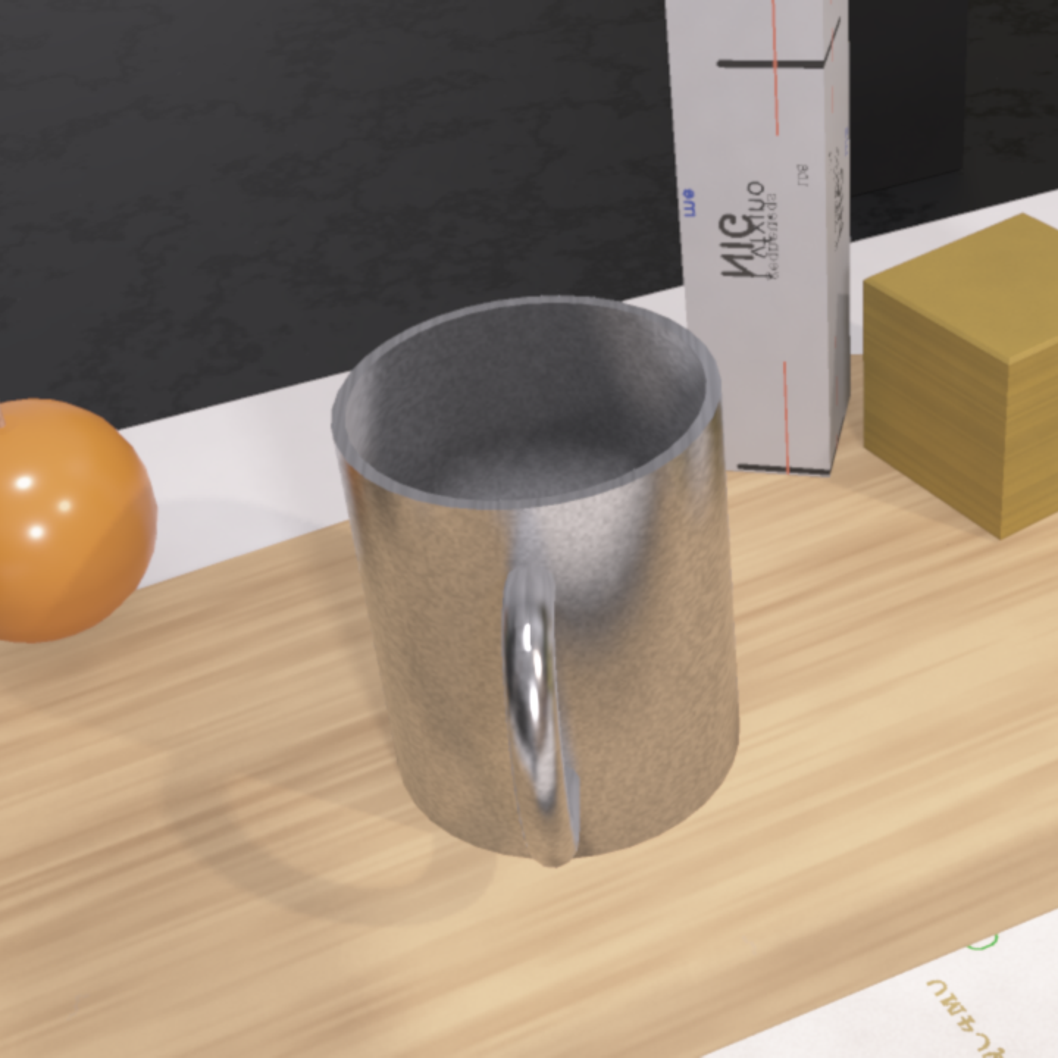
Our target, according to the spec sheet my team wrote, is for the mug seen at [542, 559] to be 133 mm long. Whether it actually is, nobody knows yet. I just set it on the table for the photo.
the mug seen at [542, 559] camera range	376 mm
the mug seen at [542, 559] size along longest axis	125 mm
